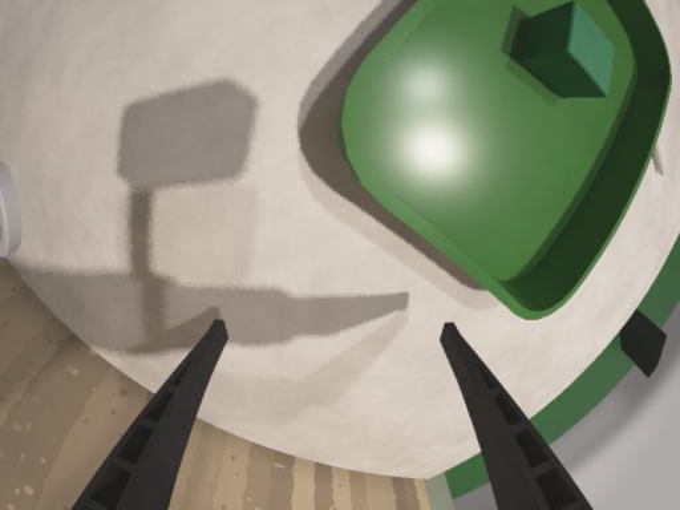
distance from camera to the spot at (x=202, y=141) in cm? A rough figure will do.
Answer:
11 centimeters
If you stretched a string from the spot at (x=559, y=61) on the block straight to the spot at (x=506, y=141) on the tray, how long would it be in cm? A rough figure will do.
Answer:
6 centimeters
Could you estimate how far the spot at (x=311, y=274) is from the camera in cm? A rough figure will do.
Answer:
15 centimeters
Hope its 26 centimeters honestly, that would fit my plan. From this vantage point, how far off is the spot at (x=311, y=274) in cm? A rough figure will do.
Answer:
15 centimeters
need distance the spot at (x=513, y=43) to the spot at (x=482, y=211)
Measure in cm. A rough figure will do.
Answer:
10 centimeters
